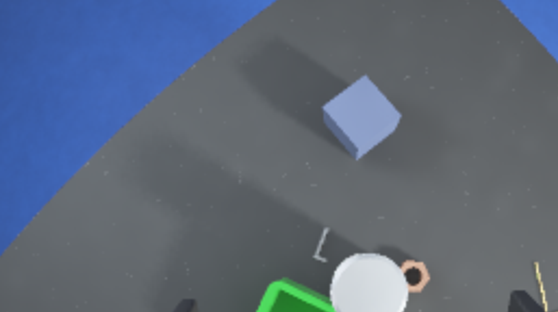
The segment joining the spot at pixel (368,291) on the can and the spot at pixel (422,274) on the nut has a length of 124 mm.
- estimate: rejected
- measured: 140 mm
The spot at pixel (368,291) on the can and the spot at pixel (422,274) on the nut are 140 mm apart.
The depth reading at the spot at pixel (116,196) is 612 mm.
